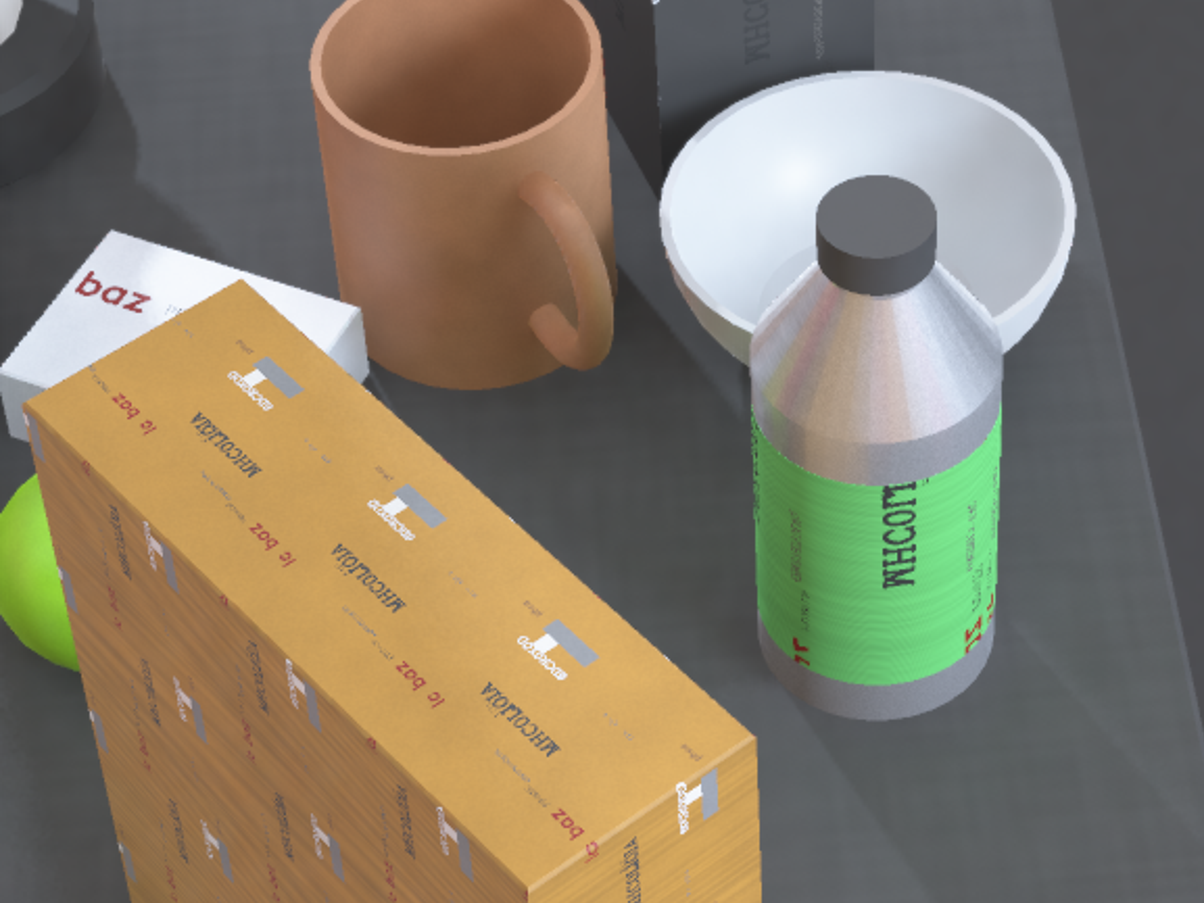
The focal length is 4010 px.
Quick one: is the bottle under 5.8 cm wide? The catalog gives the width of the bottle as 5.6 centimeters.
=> Yes
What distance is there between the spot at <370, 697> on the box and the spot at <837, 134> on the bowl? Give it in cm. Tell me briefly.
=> Straight line: 38.3 cm.
